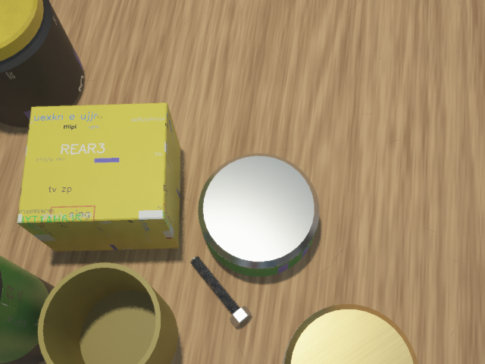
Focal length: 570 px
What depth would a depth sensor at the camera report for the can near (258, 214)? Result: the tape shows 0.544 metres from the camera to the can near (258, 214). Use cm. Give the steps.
Depth = 54.4 cm (as stated)
No estimate is needed, so the answer is 54.4 cm.
